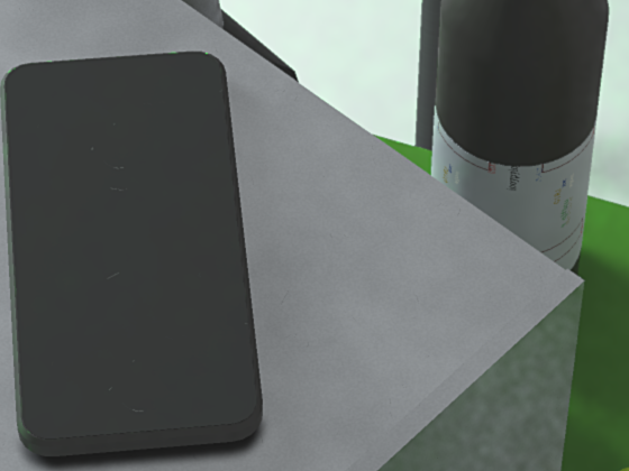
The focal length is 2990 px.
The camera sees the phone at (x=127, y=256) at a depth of 94.8 centimetres.
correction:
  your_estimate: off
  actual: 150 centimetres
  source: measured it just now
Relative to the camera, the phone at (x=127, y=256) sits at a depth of 150 centimetres.
